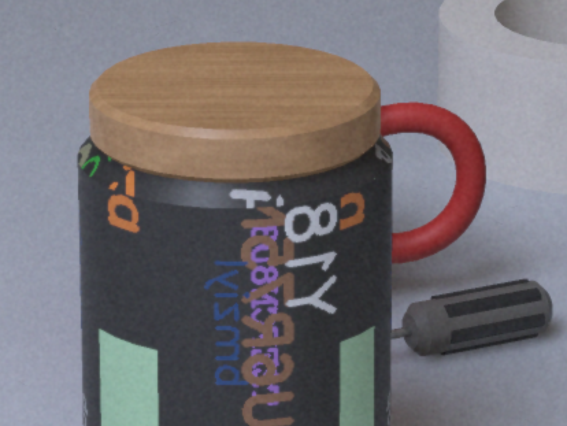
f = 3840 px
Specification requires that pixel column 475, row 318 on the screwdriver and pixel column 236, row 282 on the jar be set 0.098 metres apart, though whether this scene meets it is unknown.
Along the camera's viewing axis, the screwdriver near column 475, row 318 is 1.194 metres out.
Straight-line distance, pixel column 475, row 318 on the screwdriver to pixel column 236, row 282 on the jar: 0.195 metres.
